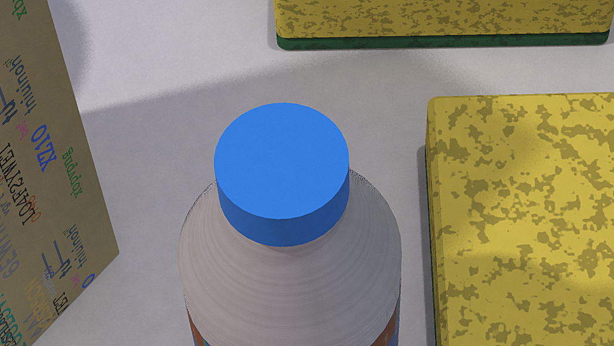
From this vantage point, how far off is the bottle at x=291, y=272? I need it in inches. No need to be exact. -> Approx. 14 inches
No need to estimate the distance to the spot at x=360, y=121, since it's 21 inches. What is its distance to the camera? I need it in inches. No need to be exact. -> 21 inches
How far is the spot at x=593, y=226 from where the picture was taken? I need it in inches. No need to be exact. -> Approx. 19 inches
